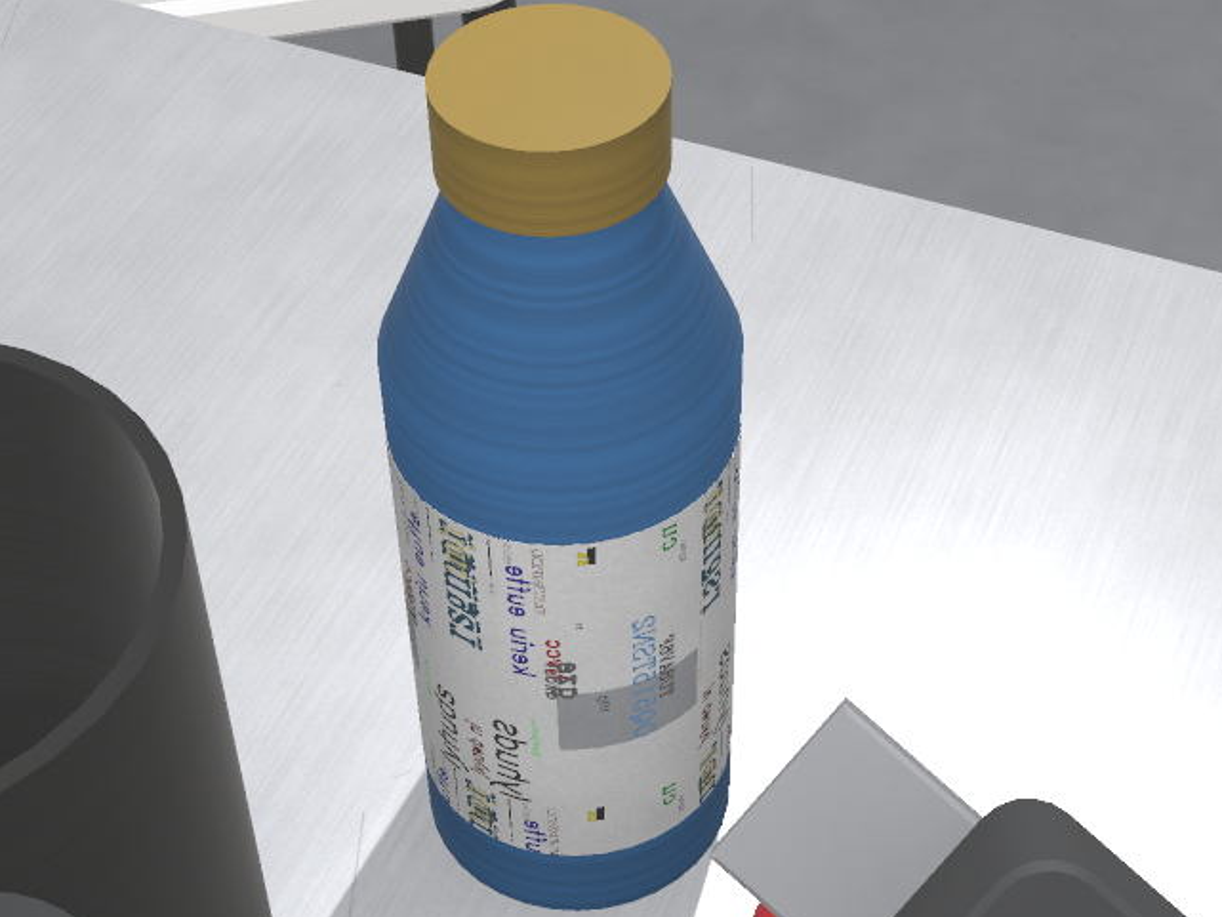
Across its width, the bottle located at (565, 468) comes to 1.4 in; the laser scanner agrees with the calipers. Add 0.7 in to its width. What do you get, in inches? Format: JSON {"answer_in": 2.1}
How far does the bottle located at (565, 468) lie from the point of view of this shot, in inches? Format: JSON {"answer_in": 9}
